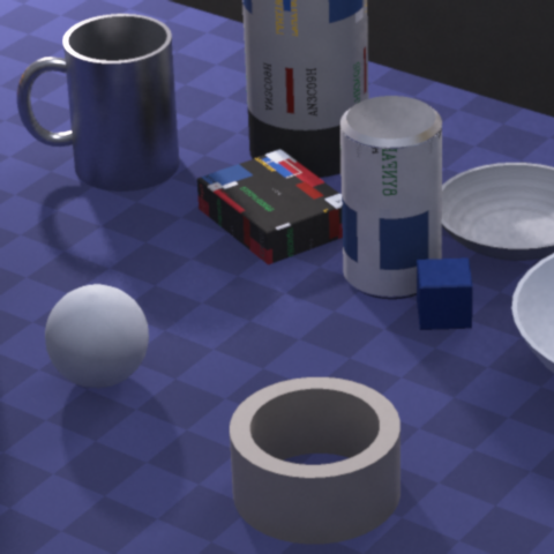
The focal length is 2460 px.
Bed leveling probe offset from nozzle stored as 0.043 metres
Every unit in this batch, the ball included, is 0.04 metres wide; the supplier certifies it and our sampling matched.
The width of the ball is 0.04 metres.
